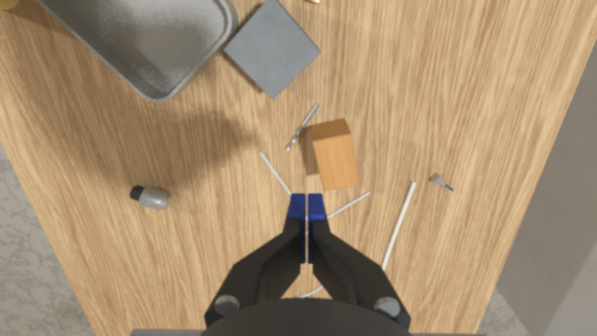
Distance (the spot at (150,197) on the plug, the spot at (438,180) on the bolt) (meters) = 0.33
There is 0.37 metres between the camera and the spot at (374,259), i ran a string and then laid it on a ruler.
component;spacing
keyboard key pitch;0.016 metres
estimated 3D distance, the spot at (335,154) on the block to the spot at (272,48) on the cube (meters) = 0.1
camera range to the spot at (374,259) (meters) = 0.37
